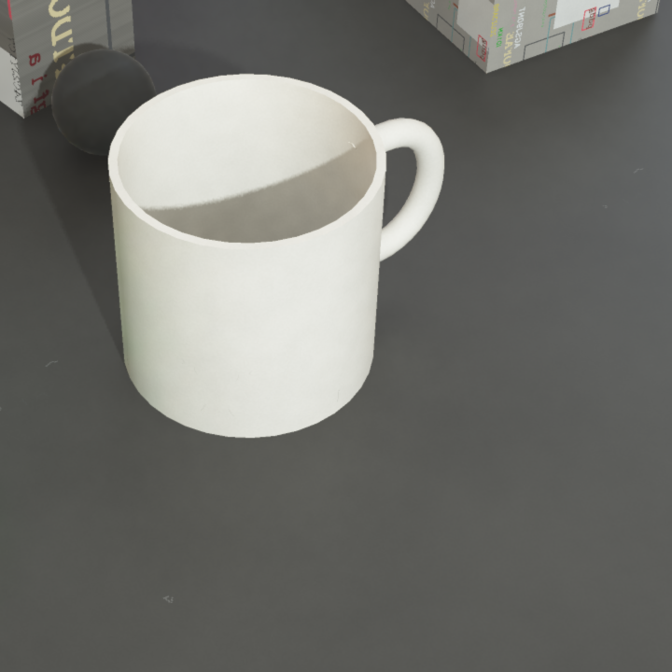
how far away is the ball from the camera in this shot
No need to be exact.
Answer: 0.66 m
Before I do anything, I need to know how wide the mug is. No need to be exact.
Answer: 0.1 m
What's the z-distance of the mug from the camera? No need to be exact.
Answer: 0.54 m
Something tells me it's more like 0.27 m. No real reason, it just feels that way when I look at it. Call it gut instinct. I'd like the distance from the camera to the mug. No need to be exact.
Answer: 0.54 m
